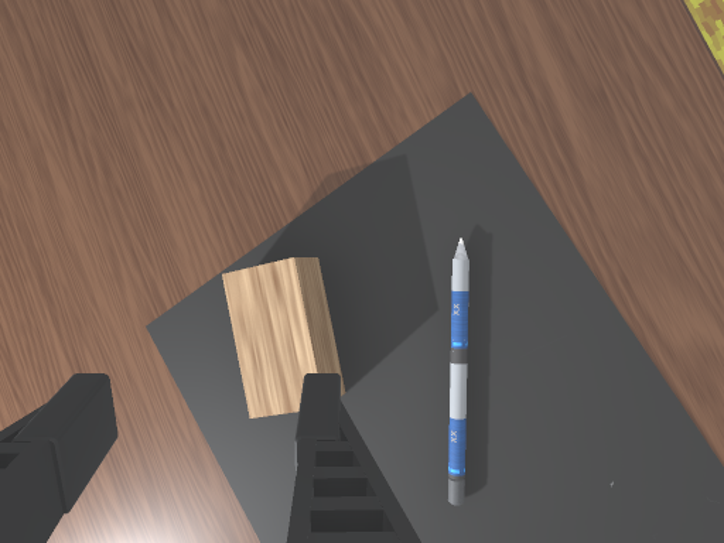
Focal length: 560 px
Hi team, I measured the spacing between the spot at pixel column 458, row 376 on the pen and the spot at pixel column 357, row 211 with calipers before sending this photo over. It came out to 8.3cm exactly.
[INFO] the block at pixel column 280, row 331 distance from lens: 23.1cm
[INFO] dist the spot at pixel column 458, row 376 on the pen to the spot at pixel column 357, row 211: 8.3cm
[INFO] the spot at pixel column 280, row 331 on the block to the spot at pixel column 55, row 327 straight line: 14.7cm
